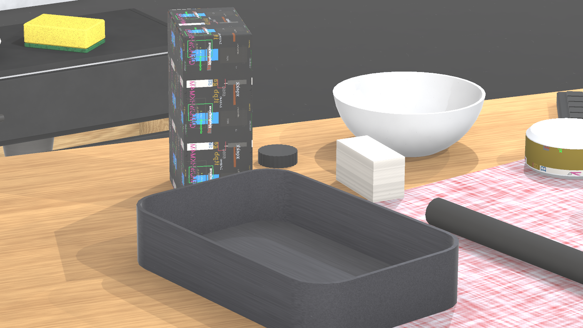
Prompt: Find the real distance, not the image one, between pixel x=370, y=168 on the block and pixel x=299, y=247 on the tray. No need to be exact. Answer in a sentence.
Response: The straight-line distance between pixel x=370, y=168 on the block and pixel x=299, y=247 on the tray is 14 cm.

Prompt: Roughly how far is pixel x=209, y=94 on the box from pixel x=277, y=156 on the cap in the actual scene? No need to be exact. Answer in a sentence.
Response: In the real scene, pixel x=209, y=94 on the box and pixel x=277, y=156 on the cap are separated by 17 cm, point to point.

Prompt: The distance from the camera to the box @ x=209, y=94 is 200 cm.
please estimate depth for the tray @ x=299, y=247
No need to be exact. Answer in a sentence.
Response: In camera coordinates, the tray @ x=299, y=247 has a depth of 194 cm.

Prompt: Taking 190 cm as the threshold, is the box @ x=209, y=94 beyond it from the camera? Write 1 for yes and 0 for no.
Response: 1

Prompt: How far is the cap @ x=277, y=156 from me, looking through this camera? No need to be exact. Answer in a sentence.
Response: The camera sees the cap @ x=277, y=156 at a depth of 216 cm.

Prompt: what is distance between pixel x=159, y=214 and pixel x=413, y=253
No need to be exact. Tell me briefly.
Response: Pixel x=159, y=214 and pixel x=413, y=253 are 24 cm apart.

